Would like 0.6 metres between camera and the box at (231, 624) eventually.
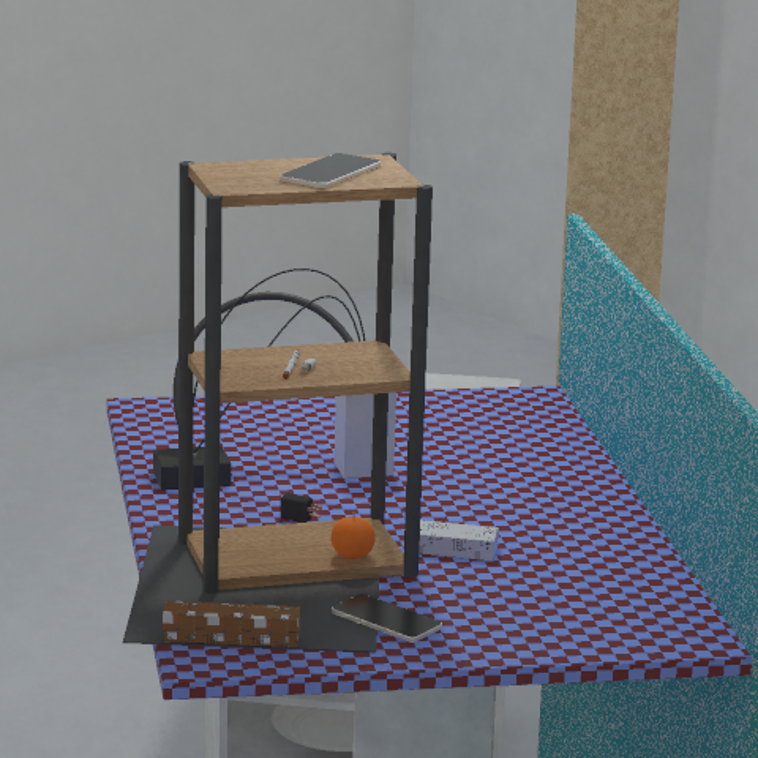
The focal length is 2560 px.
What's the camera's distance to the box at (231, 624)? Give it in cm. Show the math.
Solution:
True size ~ 5.3 cm
Endpoints: (230, 643), (232, 603)
Size in the image = sqrt((232 - 230)**2 + (643 - 603)**2) = 40 px
Depth = focal length * true size / size in the image = 2560 * 5.3 / 40 = 339.2 cm
